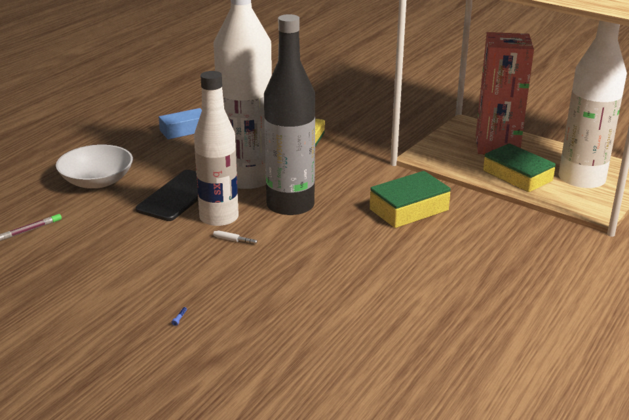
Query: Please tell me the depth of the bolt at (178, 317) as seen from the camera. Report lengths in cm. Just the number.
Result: 115.8
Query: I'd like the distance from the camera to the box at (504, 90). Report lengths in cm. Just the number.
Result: 149.1
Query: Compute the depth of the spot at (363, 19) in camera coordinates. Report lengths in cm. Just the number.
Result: 219.4
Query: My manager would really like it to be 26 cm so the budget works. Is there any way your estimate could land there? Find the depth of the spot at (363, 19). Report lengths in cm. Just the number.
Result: 219.4
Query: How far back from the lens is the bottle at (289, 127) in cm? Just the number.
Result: 131.8
